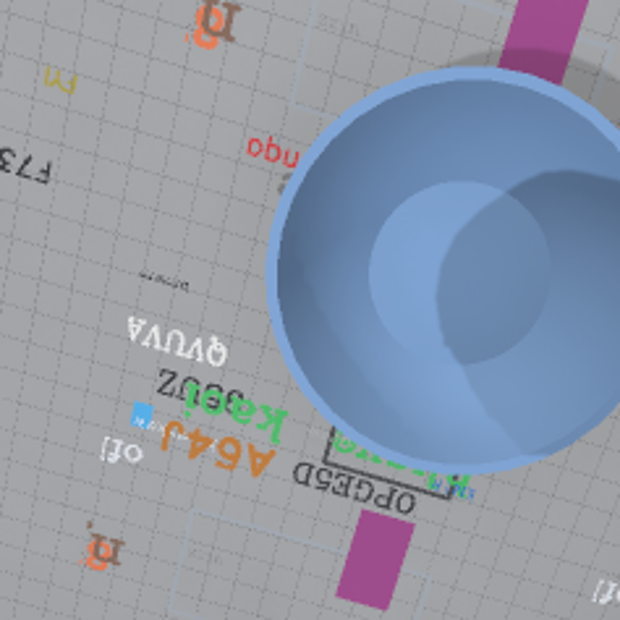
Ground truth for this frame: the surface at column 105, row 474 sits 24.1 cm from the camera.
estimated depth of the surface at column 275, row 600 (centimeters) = 23.8
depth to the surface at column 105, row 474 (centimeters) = 24.1
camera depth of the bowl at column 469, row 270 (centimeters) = 21.1
